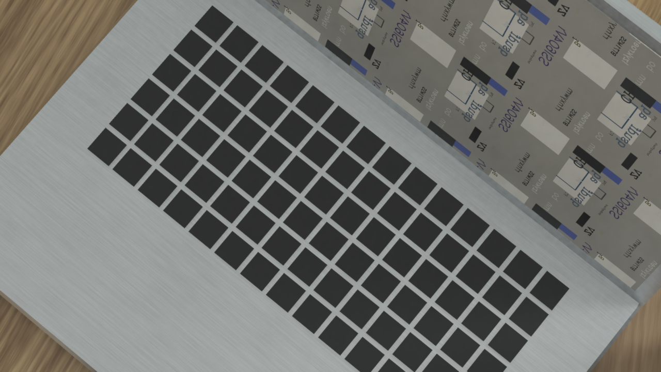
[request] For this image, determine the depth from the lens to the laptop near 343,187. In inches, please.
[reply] Around 37.9 inches
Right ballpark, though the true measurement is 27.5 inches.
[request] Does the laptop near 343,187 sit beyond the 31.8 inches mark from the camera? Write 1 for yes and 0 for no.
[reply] 0
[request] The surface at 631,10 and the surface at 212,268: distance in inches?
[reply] Around 8.5 inches
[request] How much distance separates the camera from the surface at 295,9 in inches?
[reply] Around 27.5 inches
